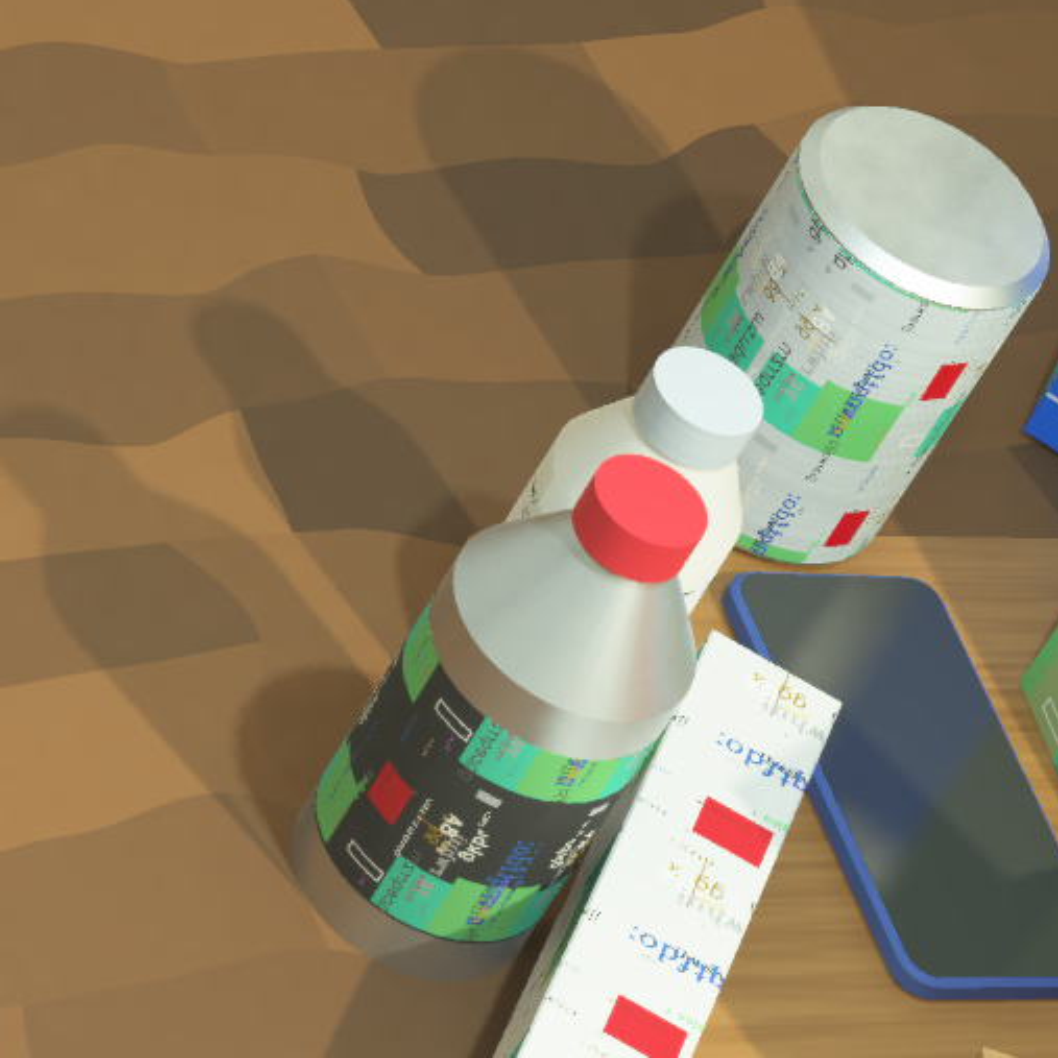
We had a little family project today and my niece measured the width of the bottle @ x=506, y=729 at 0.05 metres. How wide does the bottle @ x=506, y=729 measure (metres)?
0.05 metres

